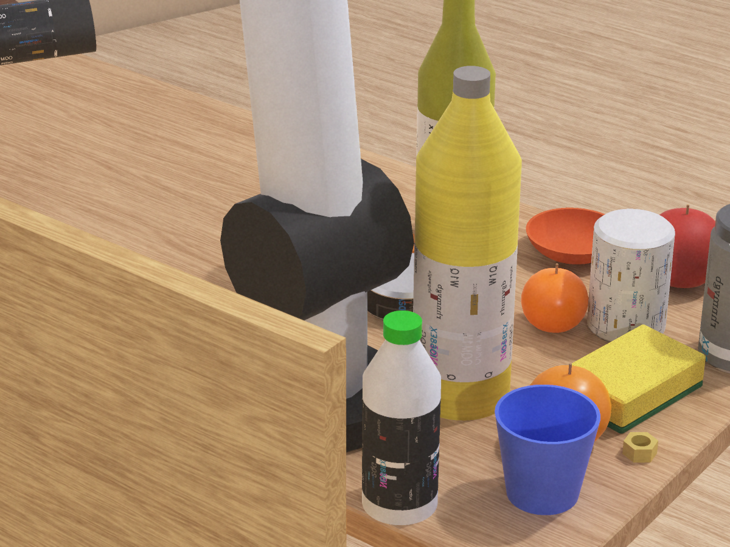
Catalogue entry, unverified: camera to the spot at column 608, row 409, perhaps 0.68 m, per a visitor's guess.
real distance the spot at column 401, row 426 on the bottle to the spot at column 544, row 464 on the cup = 0.12 m
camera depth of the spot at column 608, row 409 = 1.56 m
